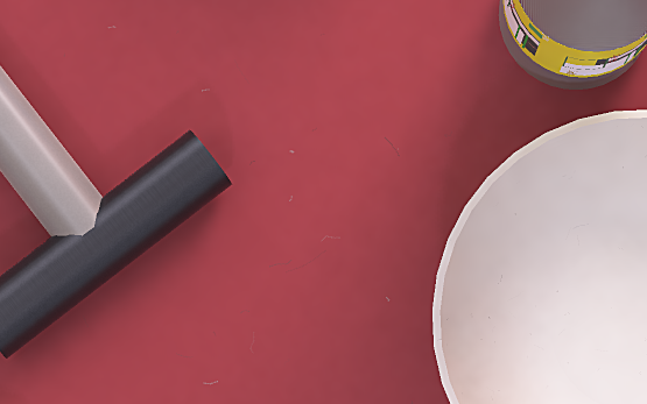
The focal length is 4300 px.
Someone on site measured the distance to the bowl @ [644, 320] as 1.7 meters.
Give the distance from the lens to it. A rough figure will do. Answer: 1.7 meters
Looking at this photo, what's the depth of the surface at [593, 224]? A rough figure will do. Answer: Around 1.7 meters
